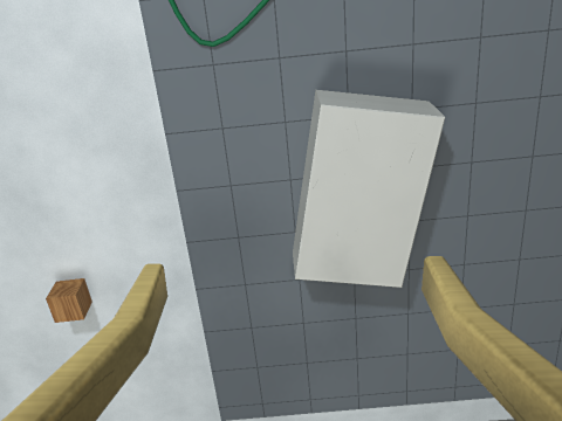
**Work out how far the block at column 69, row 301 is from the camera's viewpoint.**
About 39.4 centimeters

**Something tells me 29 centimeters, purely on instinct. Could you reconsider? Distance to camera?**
About 39.4 centimeters

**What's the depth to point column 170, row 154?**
About 36.8 centimeters

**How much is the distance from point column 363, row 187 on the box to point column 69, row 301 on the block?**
About 22.8 centimeters

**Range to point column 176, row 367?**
About 45.4 centimeters

